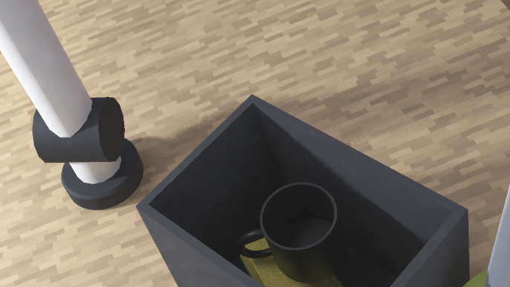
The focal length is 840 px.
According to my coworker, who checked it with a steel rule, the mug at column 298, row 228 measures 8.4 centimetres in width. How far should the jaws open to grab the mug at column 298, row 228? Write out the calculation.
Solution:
Actual size ≈ 8.4 cm (from the question)
There's nothing to calculate: the width is 8.4 cm.
